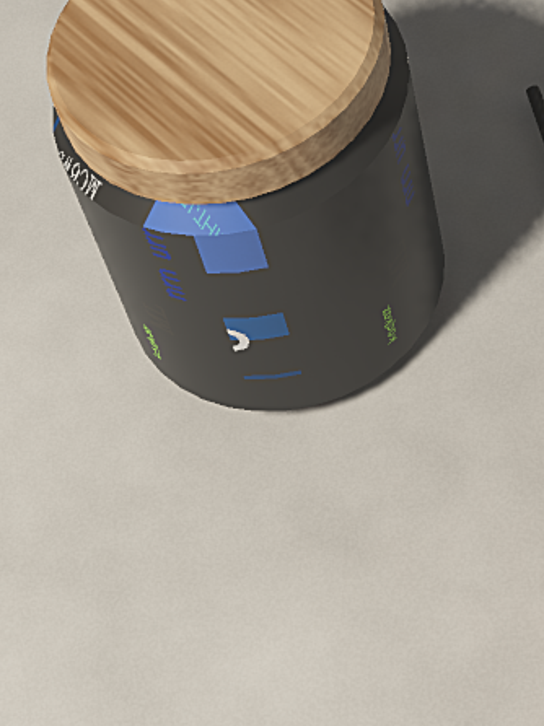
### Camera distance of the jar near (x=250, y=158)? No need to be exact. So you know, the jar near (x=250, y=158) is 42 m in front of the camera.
It looks closer to 42 centimetres, so I'd double-check that 42 m.

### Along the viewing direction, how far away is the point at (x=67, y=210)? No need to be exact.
55 centimetres.

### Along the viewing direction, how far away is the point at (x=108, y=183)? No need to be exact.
44 centimetres.

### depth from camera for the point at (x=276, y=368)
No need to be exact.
48 centimetres.

